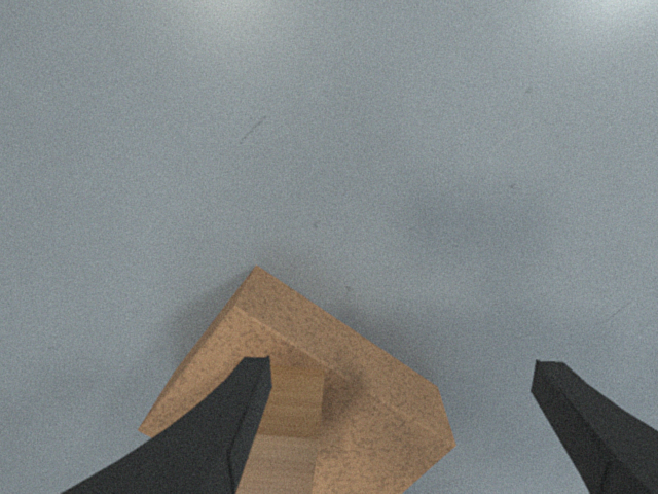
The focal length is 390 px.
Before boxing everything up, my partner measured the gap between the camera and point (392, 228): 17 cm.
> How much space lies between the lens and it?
17 cm
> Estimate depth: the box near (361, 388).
15.4 cm
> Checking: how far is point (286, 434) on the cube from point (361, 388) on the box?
4.2 cm
